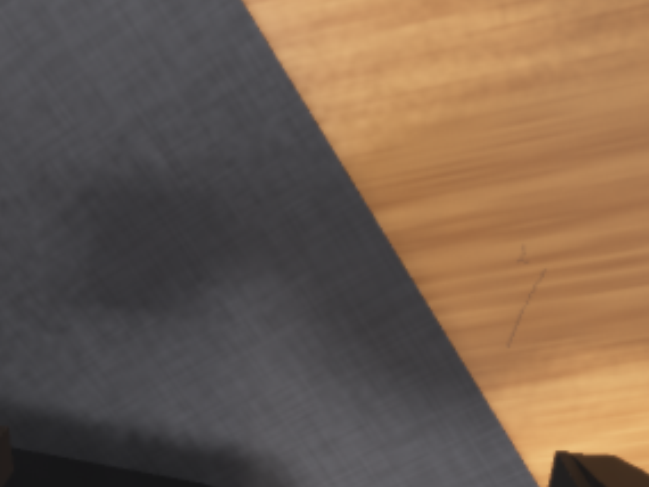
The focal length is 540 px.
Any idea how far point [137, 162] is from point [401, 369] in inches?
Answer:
2.9 in.
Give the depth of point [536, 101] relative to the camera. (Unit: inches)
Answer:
4.1 in.
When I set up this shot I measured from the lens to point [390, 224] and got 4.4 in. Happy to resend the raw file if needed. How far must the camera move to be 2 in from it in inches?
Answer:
2.4 in.
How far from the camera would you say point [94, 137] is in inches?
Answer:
4.1 in.
